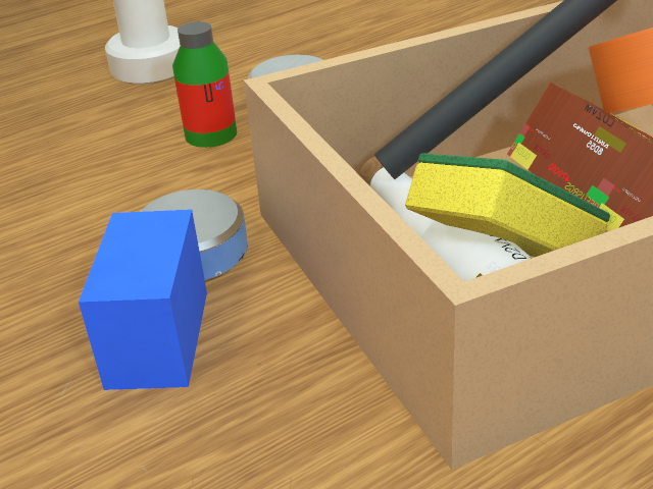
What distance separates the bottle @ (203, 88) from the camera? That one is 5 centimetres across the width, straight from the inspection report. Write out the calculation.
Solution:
Physical size ~ 5.0 cm, as given
Edges: (177, 88), (228, 80)
Apparent size = sqrt((228 - 177)**2 + (88 - 80)**2) = 52 px
Focal length ~ 900 px
Depth = focal length * physical size / apparent size = 900 * 5.0 / 52 = 86.5 cm
